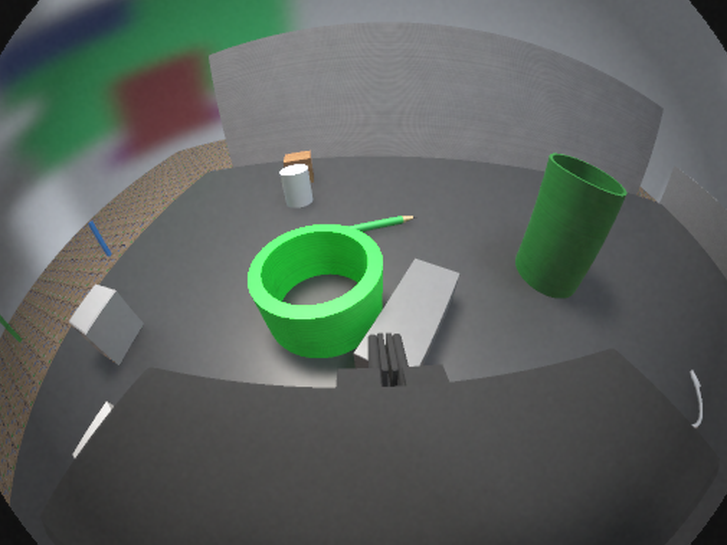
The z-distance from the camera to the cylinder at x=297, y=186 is 313 mm.
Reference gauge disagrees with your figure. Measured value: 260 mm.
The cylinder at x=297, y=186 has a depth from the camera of 260 mm.
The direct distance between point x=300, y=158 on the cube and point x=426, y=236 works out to 189 mm.
